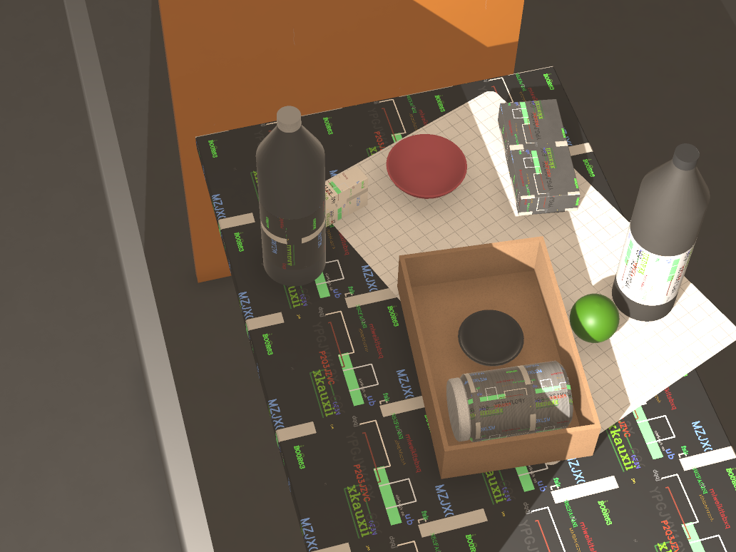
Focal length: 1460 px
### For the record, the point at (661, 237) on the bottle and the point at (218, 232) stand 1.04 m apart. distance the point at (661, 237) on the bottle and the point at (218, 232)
The direct distance between the point at (661, 237) on the bottle and the point at (218, 232) works out to 1.04 m.

